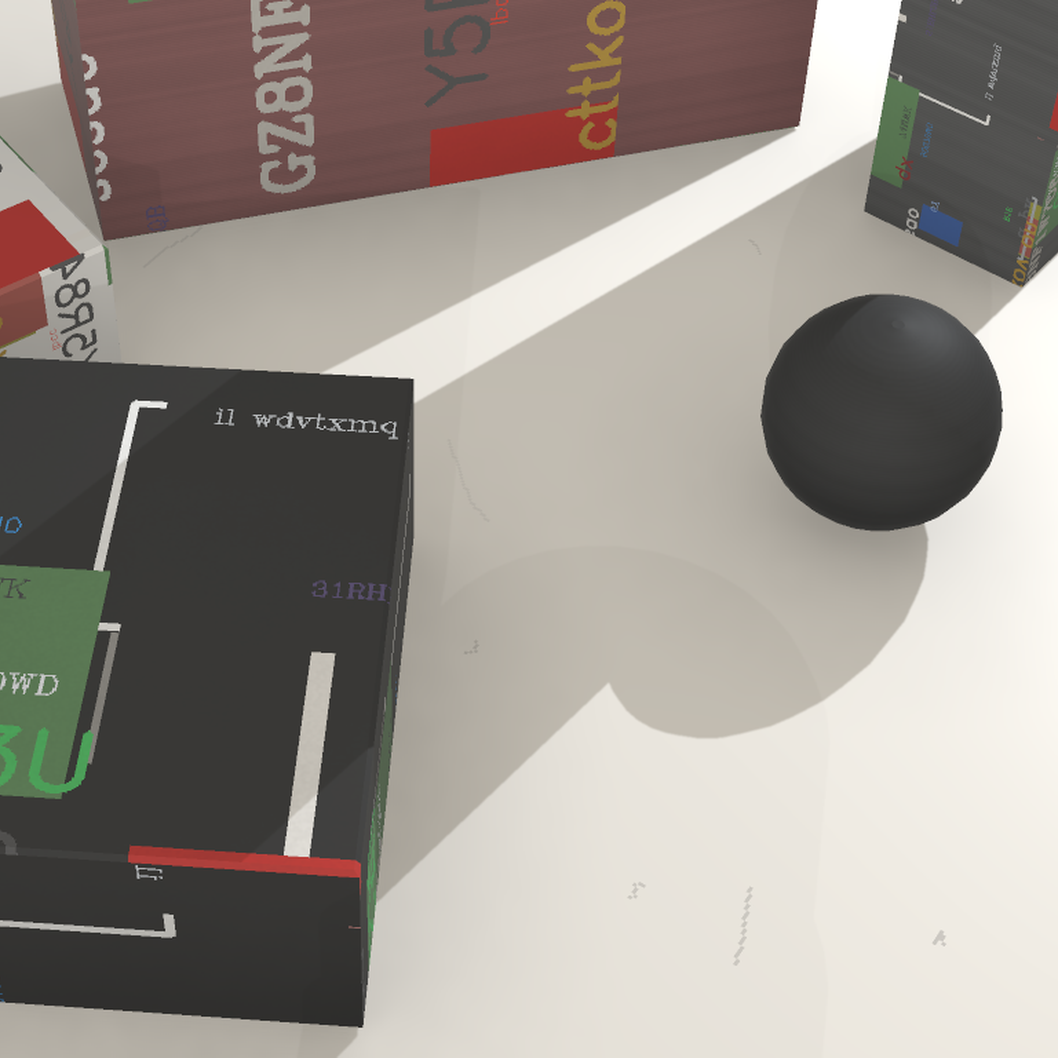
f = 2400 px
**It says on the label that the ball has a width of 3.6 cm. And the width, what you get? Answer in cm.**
3.6 cm

